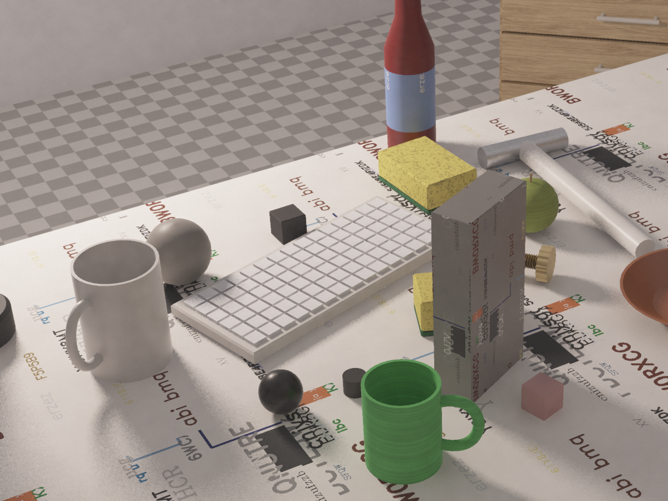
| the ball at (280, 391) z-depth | 122 centimeters |
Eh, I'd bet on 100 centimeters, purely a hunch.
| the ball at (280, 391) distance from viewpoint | 122 centimeters |
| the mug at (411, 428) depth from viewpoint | 113 centimeters |
